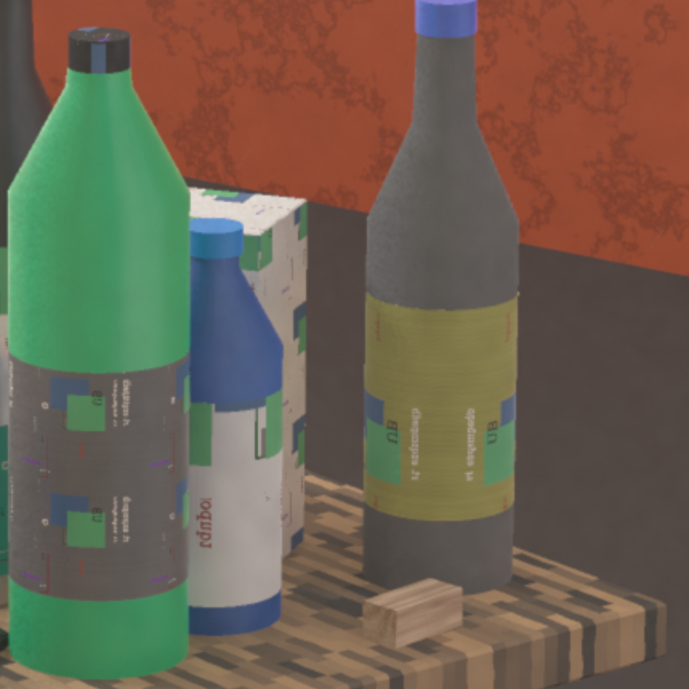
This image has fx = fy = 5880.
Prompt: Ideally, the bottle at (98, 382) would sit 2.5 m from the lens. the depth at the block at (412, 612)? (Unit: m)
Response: 2.89 m

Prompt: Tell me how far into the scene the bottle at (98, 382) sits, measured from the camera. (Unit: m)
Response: 2.81 m

